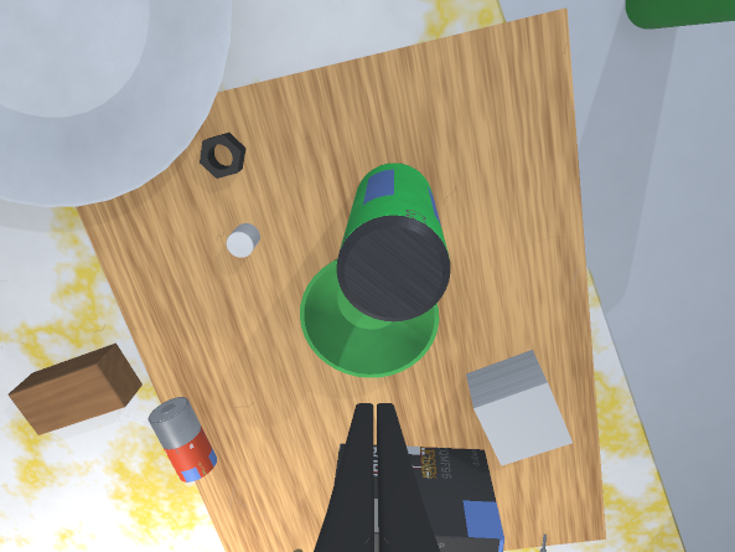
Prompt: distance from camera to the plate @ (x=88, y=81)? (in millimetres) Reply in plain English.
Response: Approximately 343 mm.

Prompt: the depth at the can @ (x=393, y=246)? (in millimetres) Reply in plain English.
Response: It's about 238 mm away.

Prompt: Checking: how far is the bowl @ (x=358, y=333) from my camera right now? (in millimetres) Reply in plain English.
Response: Maybe 401 mm.

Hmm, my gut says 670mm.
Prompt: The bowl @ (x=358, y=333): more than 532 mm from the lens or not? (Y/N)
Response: N.

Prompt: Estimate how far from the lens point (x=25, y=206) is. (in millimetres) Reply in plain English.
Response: It's about 384 mm away.

